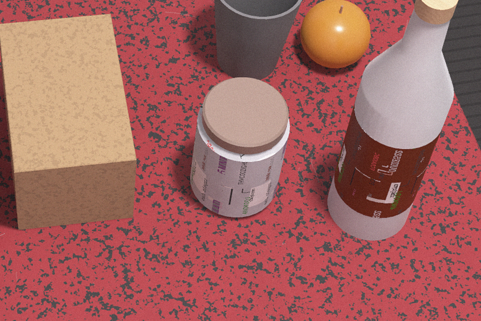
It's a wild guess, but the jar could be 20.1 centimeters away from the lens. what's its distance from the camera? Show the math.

Actual span ≈ 8.0 cm
Edge pixels: (195, 141), (284, 152)
Apparent span = √((284 - 195)² + (152 - 141)²) = 90 px
Focal length ≈ 1280 px
Distance = focal length × actual span / apparent span = 1280 × 8.0 / 90 = 113.8 cm
